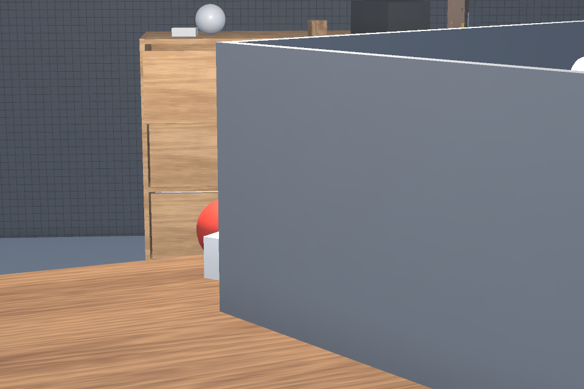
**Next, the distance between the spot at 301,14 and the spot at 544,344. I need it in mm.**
approx. 3446 mm

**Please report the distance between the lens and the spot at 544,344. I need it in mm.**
approx. 717 mm

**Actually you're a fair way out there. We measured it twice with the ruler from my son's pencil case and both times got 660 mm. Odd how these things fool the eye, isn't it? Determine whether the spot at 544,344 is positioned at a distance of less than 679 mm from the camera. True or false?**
true

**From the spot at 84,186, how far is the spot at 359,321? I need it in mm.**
approx. 3136 mm

